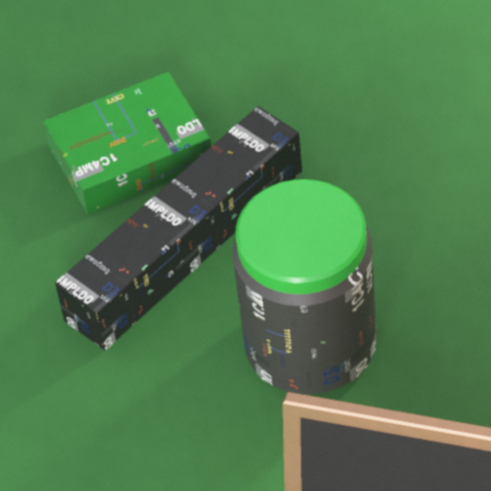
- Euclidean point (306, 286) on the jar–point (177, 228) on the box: 0.5 feet
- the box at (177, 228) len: 0.6 feet
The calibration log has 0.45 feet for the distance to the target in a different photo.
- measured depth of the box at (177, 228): 4.5 feet
